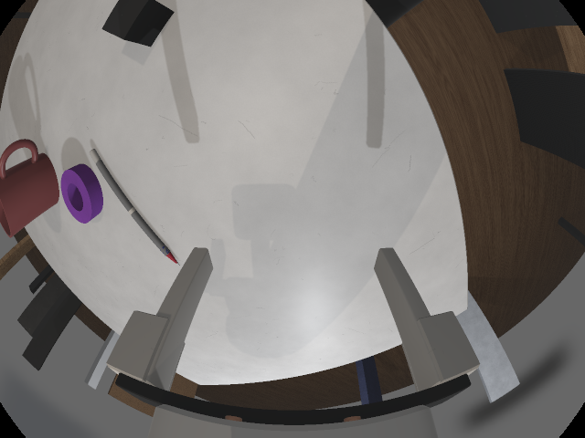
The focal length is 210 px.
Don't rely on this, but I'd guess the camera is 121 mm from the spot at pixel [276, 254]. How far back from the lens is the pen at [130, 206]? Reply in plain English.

About 160 mm from the camera.

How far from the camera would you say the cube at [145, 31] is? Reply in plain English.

82 mm.

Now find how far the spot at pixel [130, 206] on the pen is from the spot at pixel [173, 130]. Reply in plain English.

It comes to 86 mm.

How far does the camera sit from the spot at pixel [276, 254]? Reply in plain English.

Maybe 185 mm.

